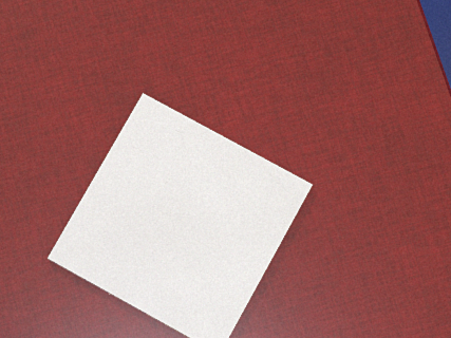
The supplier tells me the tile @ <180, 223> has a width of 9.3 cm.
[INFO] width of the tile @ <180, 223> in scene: 9.3 cm
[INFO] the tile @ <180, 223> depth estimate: 78.5 cm
